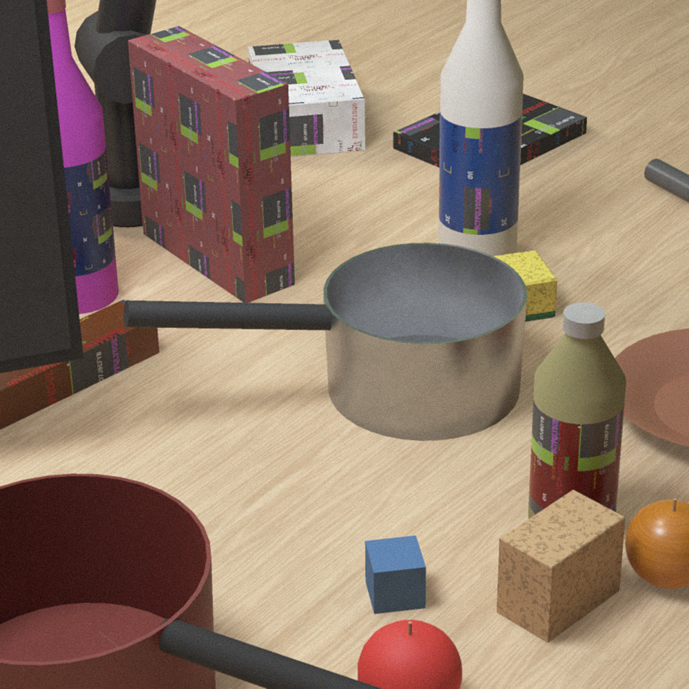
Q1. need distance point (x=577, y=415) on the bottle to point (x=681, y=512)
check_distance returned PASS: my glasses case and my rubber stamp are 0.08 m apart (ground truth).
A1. ~0.1 m.

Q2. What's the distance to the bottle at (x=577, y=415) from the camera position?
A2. ~1.34 m.

